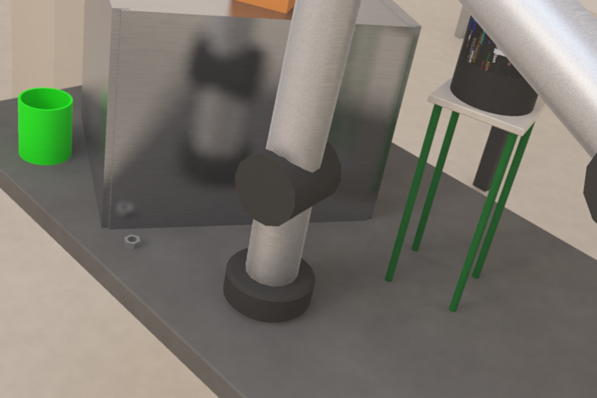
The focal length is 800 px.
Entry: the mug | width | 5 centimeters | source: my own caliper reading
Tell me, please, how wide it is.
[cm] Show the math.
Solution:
Real size = 5.0 cm (given)
No estimate is needed, so the answer is 5.0 cm.
